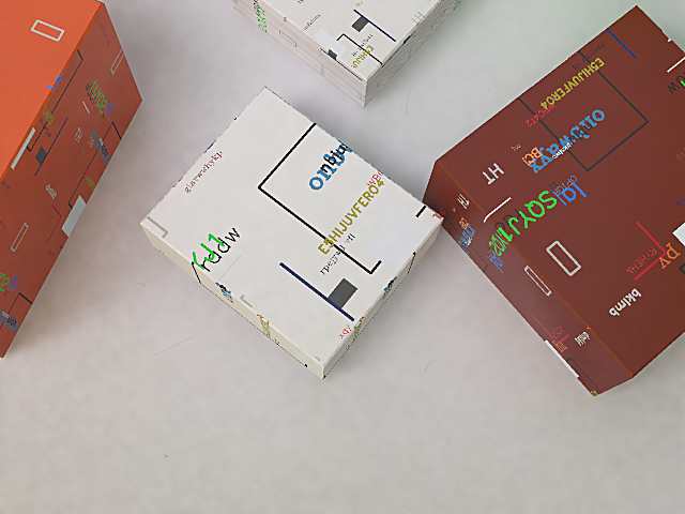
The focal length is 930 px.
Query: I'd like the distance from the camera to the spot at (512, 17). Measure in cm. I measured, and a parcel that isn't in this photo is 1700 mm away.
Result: 40.8
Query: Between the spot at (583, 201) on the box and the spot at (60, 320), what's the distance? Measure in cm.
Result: 20.5
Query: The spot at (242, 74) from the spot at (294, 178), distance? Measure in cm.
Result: 7
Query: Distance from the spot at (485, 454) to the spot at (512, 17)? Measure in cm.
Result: 19
